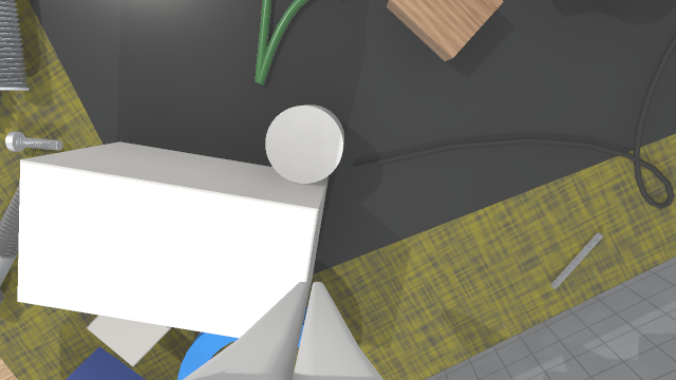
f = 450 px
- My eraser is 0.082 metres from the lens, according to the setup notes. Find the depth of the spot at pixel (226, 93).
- 0.254 metres
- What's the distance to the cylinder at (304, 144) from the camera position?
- 0.221 metres
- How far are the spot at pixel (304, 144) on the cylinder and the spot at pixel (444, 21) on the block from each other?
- 0.093 metres
